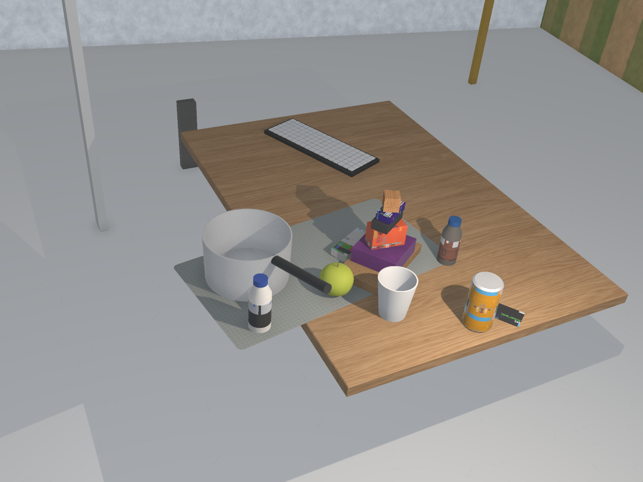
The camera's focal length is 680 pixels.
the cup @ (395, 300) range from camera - 1.43m
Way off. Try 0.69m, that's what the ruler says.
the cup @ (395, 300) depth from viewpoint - 0.69m
